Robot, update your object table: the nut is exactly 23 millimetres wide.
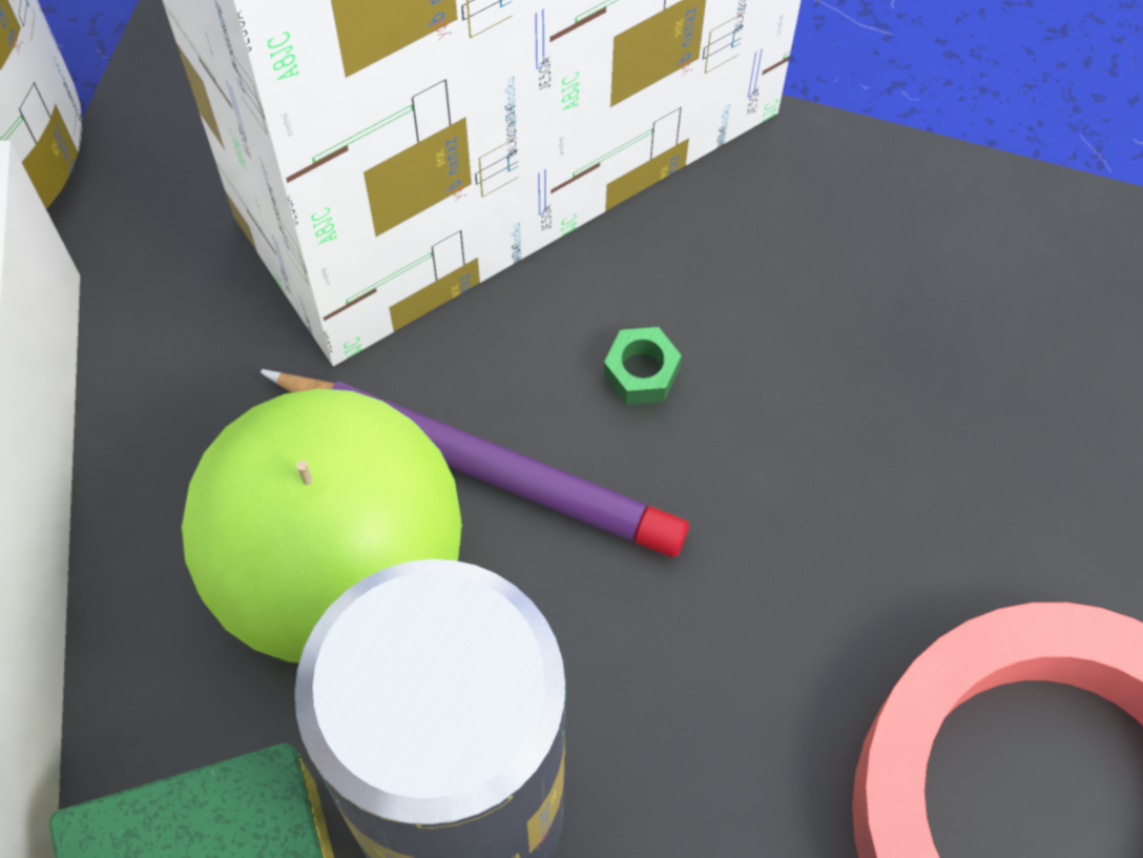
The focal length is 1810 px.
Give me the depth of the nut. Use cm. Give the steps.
Actual size ≈ 2.3 cm (as stated)
Edge pixels: (605, 368), (679, 363)
Size in the image = √((679 − 605)² + (368 − 363)²) = 74 px
Distance = focal length × actual size ÷ size in the image = 1810 × 2.3 ÷ 74 = 56.3 cm
